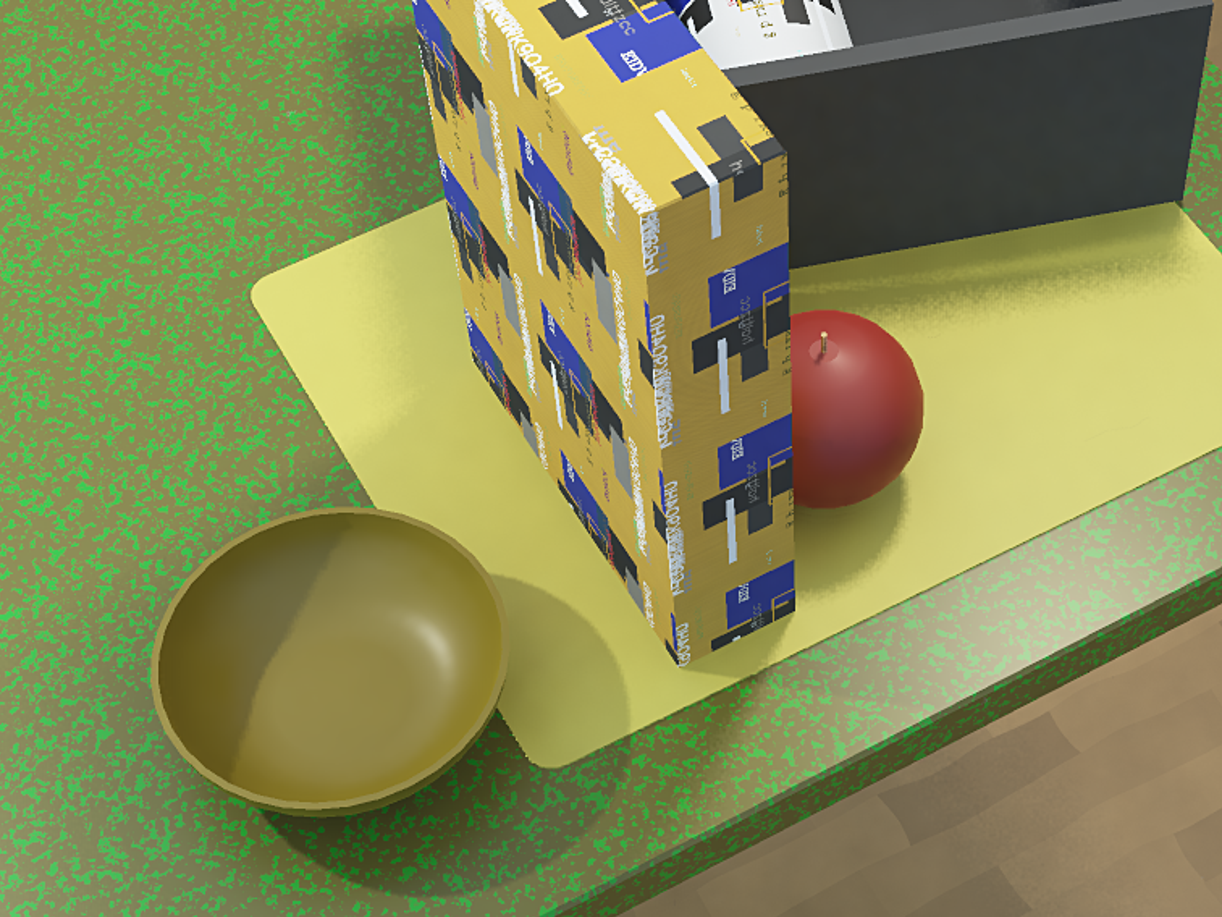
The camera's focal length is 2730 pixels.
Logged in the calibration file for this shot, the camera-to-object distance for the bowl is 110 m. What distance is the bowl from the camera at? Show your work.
110 m can't be right, so I'll go by the picture.
Physical size ≈ 14.2 cm
Edge pixels: (152, 661), (506, 661)
Size in pixels = 506 − 152 = 354 px
Distance = focal length × physical size ÷ size in pixels = 2730 × 14.2 ÷ 354 = 109.5 cm
